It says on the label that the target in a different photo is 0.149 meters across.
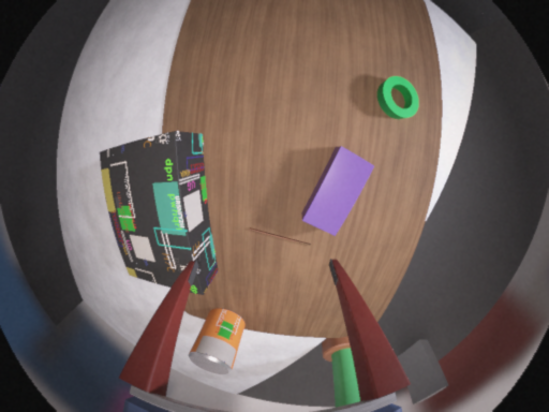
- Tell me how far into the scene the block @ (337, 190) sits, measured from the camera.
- Looks like 0.191 meters.
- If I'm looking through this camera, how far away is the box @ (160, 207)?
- Close to 0.181 meters.
